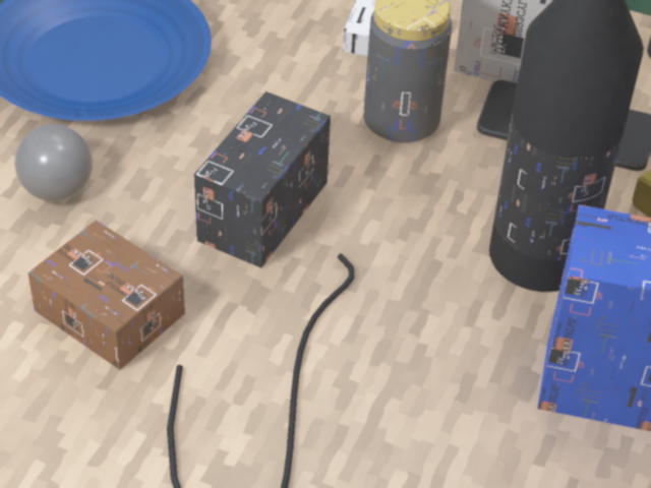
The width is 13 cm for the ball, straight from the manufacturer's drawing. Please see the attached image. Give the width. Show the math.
Actual span ≈ 13.0 cm (as stated)
No estimate is needed, so the answer is 13.0 cm.
